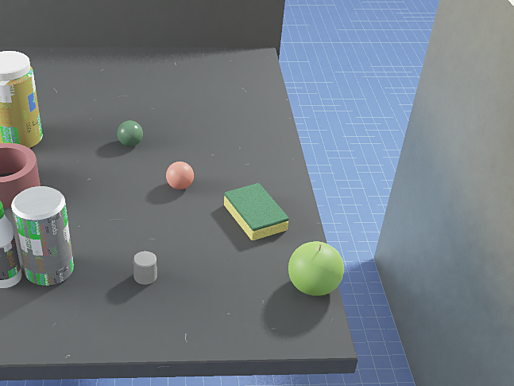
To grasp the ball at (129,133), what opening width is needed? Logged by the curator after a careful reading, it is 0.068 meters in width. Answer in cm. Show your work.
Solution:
True span = 6.8 cm (given)
So the width is 6.8 cm.
